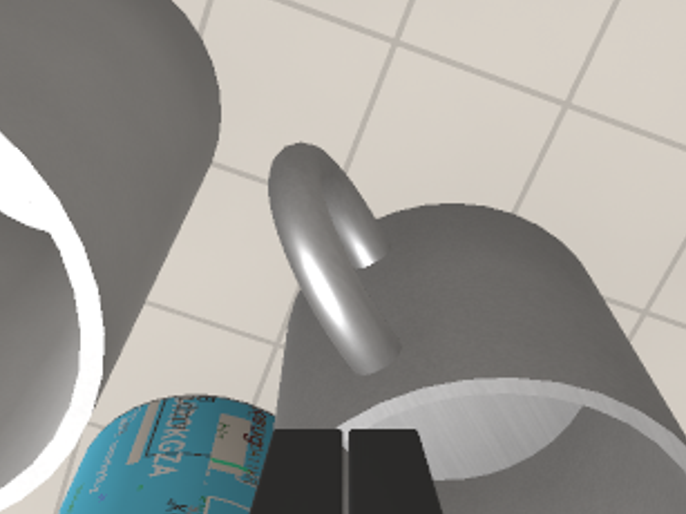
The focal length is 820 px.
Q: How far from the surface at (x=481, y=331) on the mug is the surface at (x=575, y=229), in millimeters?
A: 70 millimetres.
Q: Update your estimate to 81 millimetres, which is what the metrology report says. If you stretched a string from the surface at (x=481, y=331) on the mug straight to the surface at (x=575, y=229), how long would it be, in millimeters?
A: 81 millimetres.
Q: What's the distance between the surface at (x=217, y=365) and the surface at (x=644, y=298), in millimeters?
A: 131 millimetres.
